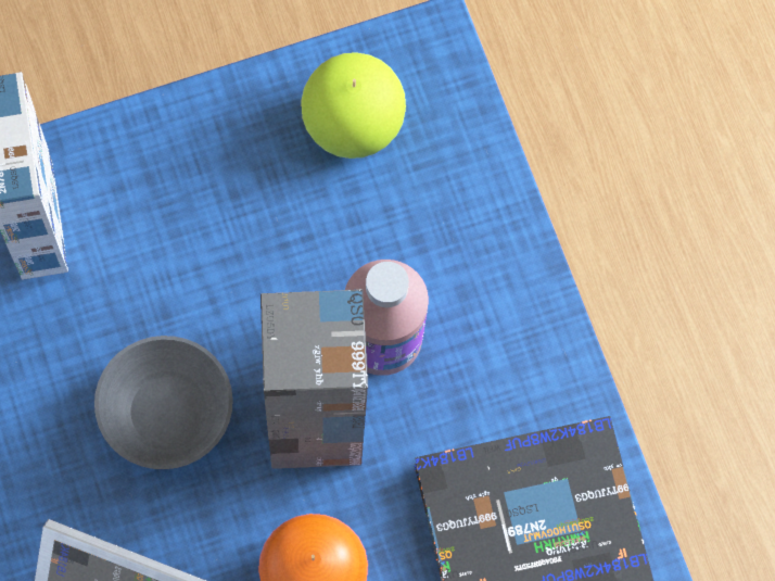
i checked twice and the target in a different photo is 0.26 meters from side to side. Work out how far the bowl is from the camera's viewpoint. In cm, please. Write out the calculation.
Real size ≈ 10.2 cm
Endpoints: (94, 402), (231, 402)
Size in pixels = 231 - 94 = 137 px
Focal length ≈ 2050 px
Depth = focal length · real size / size in pixels = 2050 · 10.2 / 137 = 152.6 cm
